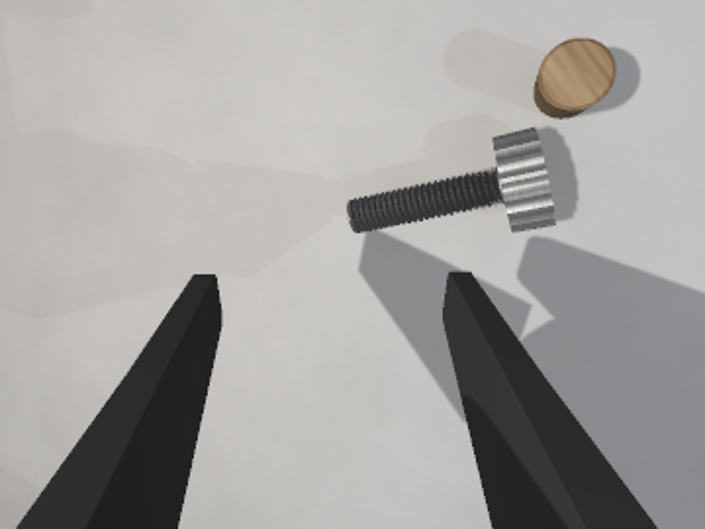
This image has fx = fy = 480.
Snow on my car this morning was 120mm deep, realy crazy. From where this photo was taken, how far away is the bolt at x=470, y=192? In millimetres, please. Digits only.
185
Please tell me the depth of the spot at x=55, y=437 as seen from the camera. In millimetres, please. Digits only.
334
